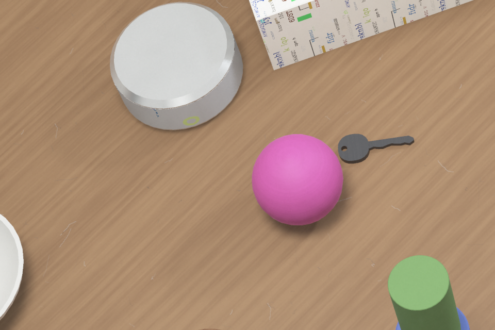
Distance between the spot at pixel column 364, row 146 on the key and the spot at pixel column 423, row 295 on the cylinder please 20.7 centimeters.
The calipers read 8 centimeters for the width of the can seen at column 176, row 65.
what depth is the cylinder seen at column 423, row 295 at 85 centimeters.
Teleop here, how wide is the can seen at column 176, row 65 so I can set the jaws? 8 centimeters.
